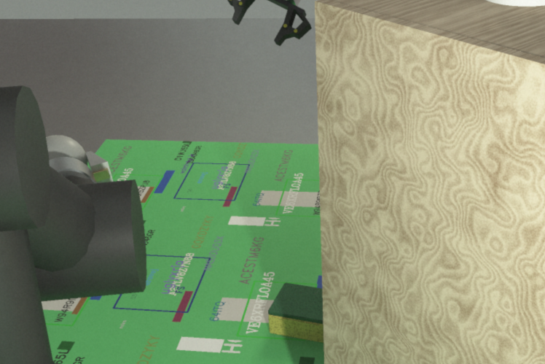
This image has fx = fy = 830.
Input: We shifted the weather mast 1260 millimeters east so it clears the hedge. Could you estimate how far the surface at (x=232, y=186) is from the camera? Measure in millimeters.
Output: The surface at (x=232, y=186) sits about 1463 millimeters away.
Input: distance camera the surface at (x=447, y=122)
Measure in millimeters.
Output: The surface at (x=447, y=122) sits about 575 millimeters away.
